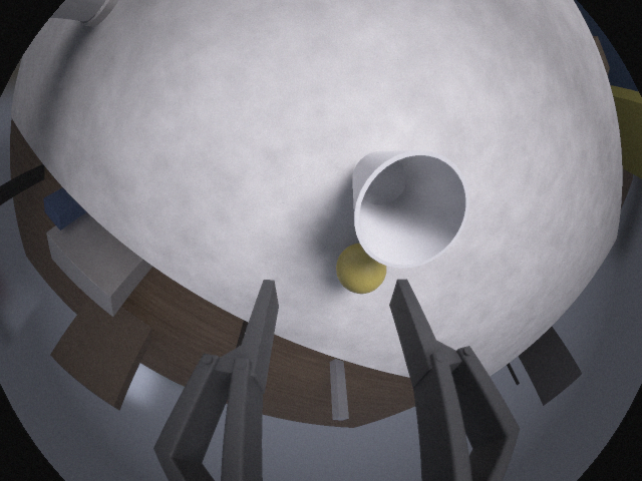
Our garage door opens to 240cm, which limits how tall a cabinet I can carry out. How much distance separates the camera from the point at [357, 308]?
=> The point at [357, 308] has a depth from the camera of 31.2cm.
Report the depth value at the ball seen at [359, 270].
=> The ball seen at [359, 270] sits 21.1cm from the camera.
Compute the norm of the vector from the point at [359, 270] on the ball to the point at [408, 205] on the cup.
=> The 3D distance between the point at [359, 270] on the ball and the point at [408, 205] on the cup comes to 8.1cm.
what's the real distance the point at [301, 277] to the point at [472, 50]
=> Between the point at [301, 277] and the point at [472, 50], the distance is 35.5cm.
